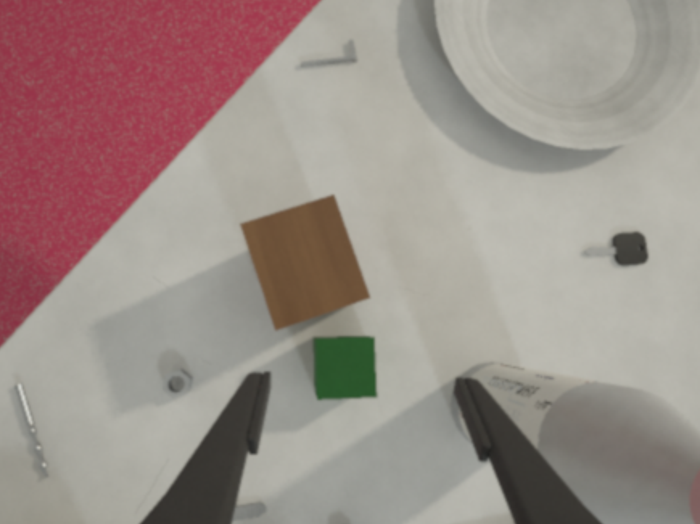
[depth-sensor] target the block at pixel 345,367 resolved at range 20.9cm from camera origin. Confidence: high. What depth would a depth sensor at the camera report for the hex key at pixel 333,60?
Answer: 25.8cm
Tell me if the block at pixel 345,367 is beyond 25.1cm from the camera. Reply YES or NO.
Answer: NO
